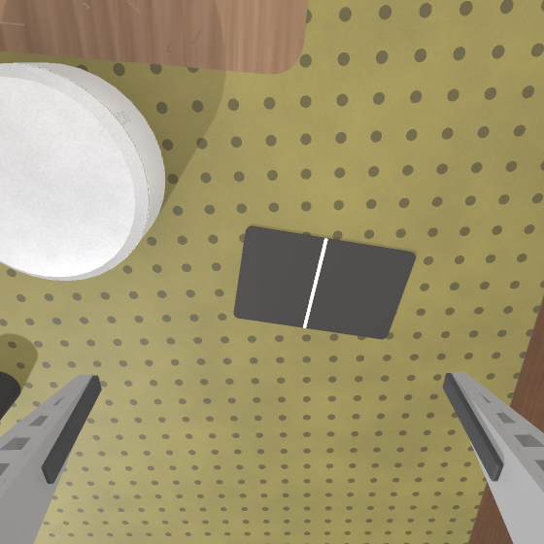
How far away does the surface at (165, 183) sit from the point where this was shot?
About 19.1 cm from the camera.
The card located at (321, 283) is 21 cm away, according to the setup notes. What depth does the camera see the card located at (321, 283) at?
Depth: 21 cm.
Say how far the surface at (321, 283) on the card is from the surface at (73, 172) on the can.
Straight line: 12.2 cm.
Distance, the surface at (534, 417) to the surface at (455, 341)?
50 cm
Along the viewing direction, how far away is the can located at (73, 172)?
Depth: 15.2 cm.
